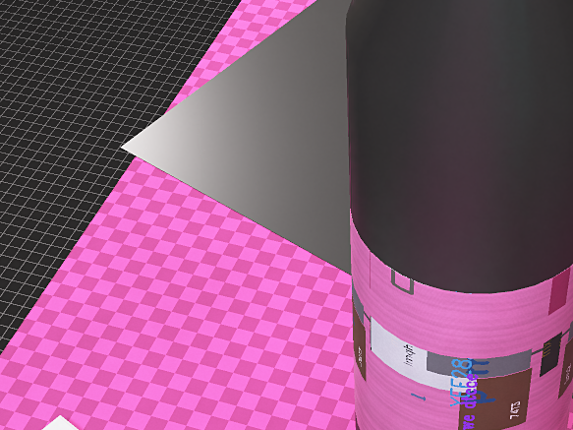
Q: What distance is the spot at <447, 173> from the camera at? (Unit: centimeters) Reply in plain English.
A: Maybe 40 centimeters.
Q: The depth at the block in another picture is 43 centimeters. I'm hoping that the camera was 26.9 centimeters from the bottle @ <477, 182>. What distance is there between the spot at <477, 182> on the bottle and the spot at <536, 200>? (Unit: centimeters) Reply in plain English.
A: Approximately 2.1 centimeters.
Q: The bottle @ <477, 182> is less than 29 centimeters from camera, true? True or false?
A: false
